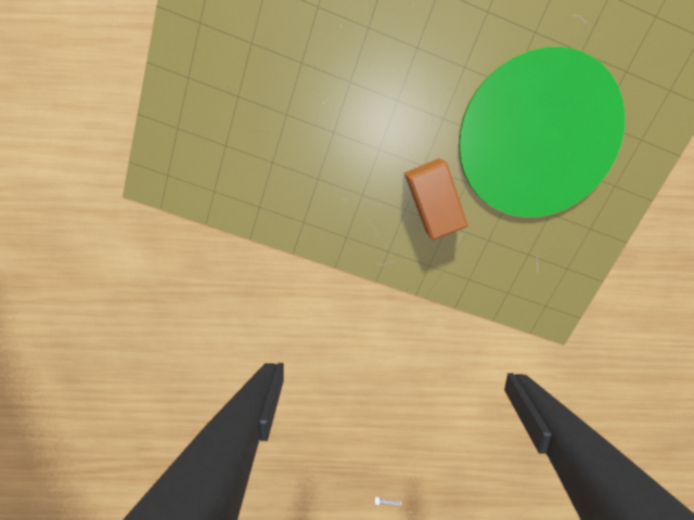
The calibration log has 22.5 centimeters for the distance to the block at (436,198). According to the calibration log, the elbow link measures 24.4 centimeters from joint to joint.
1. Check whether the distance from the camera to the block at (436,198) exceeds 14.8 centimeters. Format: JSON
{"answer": true}
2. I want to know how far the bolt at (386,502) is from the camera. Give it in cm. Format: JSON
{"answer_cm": 32.8}
